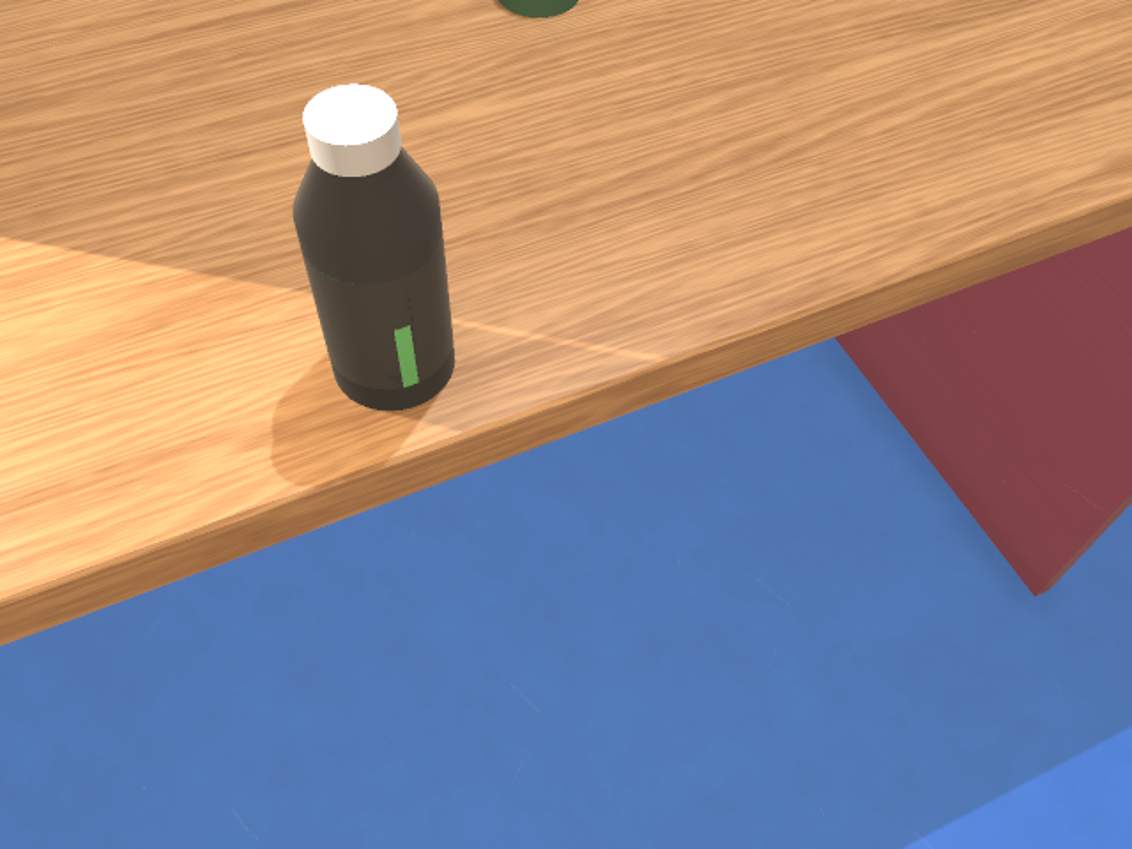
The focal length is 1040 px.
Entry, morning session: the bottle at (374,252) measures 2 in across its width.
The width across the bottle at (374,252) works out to 2 in.
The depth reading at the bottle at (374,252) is 14.2 in.
